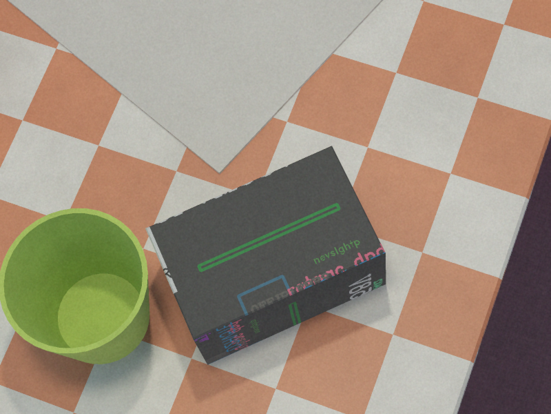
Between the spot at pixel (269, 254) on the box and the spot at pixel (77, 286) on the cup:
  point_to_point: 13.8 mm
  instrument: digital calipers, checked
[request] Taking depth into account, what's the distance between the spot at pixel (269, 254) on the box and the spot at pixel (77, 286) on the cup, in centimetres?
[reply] That 13.8 mm doesn't fit this picture. I'd estimate 13.8 centimetres.
